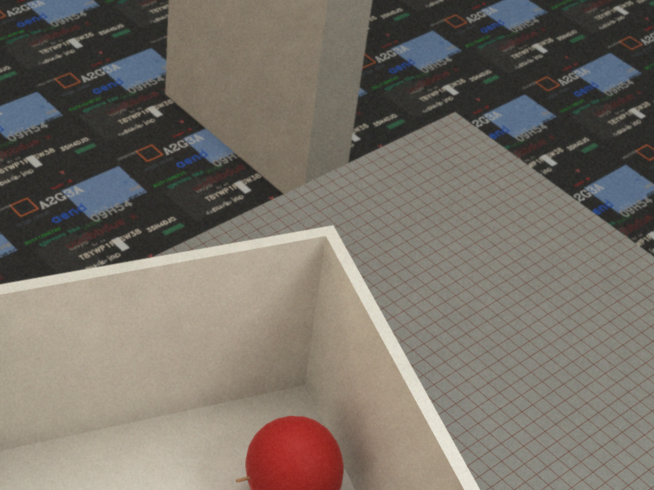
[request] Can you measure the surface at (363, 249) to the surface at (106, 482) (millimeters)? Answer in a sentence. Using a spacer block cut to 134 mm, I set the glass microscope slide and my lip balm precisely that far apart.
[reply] A straight line from the surface at (363, 249) to the surface at (106, 482) would be 355 mm long.
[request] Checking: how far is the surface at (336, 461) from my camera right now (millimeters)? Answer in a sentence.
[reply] Measured from the camera, the surface at (336, 461) is 1064 mm away.
